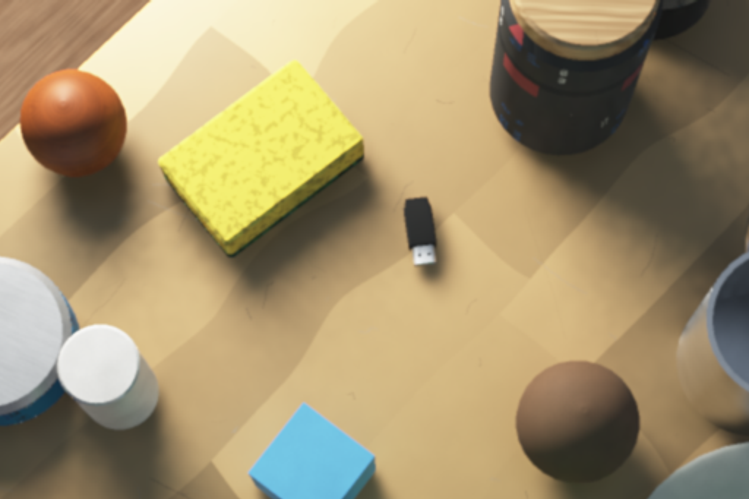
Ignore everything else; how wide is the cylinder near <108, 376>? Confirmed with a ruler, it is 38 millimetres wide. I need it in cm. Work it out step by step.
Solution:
True size = 3.8 cm (your figure)
Answer: 3.8 cm
